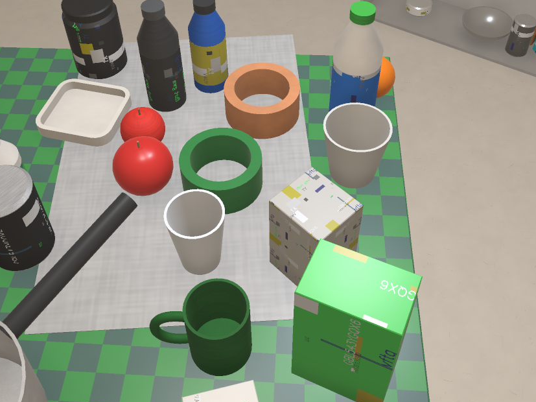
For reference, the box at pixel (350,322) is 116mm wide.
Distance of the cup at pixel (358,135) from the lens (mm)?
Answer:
1044
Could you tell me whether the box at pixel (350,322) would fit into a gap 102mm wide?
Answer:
no
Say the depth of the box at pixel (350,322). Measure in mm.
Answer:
673
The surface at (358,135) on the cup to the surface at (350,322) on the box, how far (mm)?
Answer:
420
